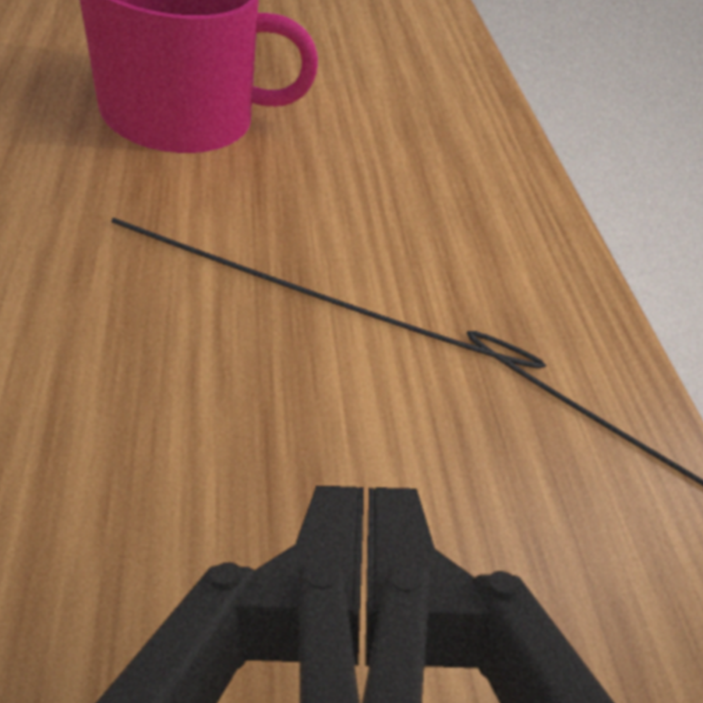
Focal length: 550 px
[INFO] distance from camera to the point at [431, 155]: 37 centimetres.
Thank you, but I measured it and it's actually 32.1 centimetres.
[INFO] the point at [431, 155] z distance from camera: 32.1 centimetres.
